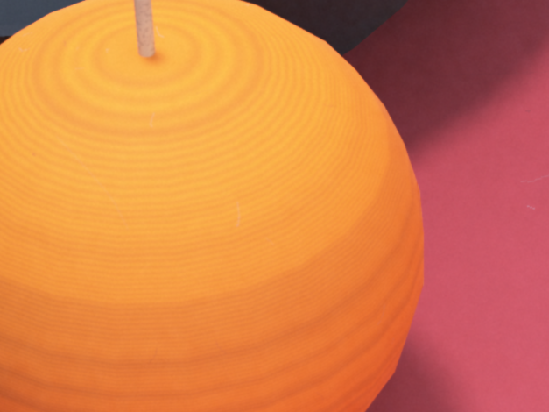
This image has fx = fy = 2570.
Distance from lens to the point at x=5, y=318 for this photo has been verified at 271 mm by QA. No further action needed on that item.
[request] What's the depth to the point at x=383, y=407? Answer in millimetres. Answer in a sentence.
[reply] That's 314 mm.
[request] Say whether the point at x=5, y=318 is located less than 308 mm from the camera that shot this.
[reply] yes
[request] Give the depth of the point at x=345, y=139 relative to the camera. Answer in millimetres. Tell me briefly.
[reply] 278 mm from the camera.
